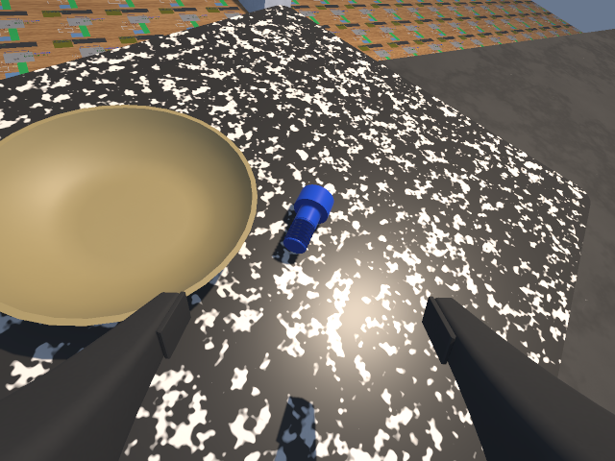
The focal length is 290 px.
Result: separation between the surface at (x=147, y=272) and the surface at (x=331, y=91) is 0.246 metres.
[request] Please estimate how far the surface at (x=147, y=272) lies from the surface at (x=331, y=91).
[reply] 0.246 metres
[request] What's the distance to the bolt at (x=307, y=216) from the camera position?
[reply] around 0.185 metres
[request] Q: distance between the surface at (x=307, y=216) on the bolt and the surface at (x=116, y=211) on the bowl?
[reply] around 0.118 metres
